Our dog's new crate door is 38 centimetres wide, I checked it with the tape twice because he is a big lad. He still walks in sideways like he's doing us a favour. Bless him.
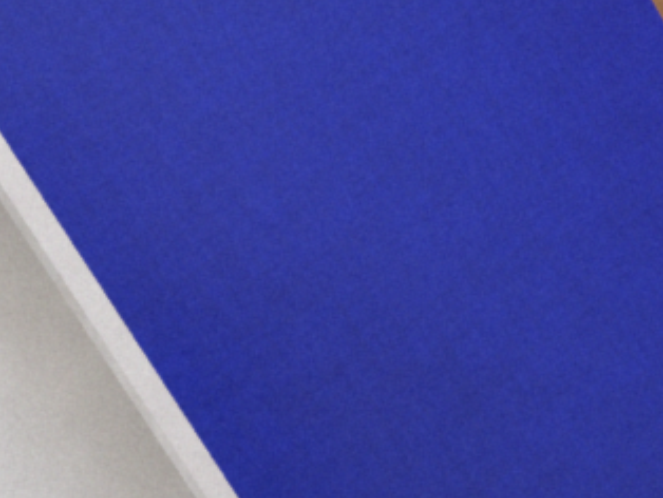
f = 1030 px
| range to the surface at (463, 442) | 22 centimetres |
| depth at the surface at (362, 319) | 21 centimetres |
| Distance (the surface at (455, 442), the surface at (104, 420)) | 7 centimetres |
